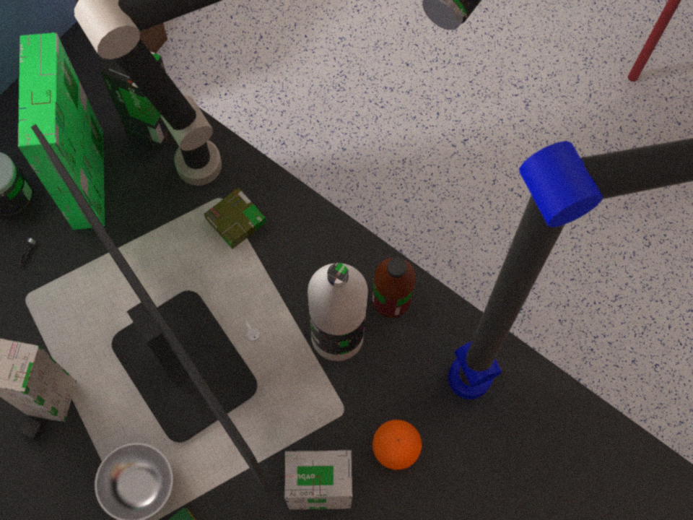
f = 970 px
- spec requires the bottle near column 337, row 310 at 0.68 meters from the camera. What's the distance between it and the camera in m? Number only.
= 1.39
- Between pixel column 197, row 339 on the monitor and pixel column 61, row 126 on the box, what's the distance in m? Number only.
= 0.41
